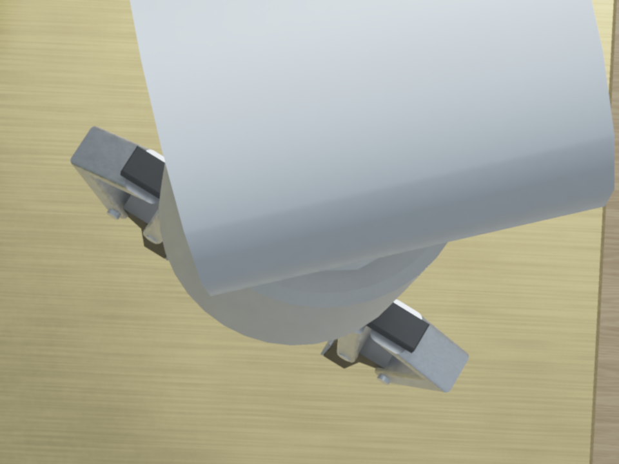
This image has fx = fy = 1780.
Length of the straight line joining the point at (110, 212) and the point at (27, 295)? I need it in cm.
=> Roughly 30.7 centimetres in a straight line.
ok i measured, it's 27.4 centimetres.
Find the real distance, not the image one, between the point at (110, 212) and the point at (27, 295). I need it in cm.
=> Straight line: 27.4 centimetres.
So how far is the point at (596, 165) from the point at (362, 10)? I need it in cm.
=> 4.9 centimetres
